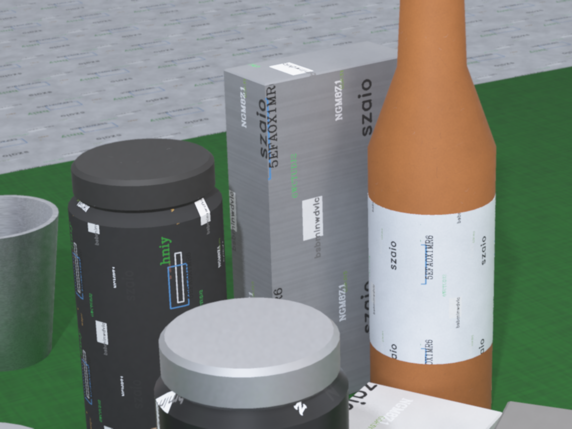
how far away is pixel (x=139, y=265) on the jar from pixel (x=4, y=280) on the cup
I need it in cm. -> Roughly 15.8 cm.
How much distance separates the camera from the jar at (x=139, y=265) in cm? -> I'd estimate 64.9 cm.
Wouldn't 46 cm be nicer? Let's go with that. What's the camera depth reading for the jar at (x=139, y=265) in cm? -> The depth is 64.9 cm.
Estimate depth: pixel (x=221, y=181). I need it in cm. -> 109.4 cm from the camera.
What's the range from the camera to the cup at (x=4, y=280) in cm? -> It's roughly 78.3 cm from the lens.
